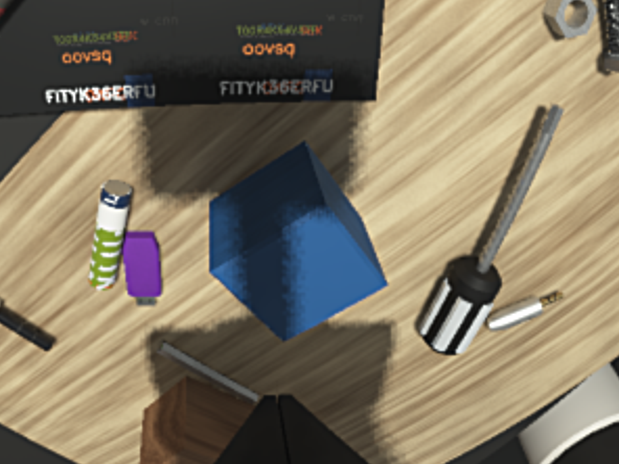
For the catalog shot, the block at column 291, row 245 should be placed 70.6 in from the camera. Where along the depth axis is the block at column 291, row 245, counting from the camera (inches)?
6.1 in
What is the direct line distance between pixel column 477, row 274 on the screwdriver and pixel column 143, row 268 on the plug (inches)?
5.1 in
